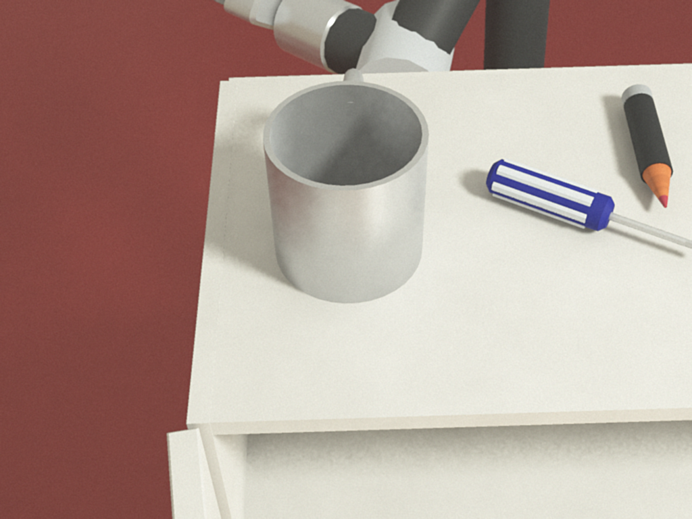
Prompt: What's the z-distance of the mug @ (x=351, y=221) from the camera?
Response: 17 inches

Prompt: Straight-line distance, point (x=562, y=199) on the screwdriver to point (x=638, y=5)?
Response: 112.4 inches

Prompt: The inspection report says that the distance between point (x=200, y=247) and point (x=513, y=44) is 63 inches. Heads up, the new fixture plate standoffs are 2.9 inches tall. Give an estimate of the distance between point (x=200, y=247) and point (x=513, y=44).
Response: 63 inches

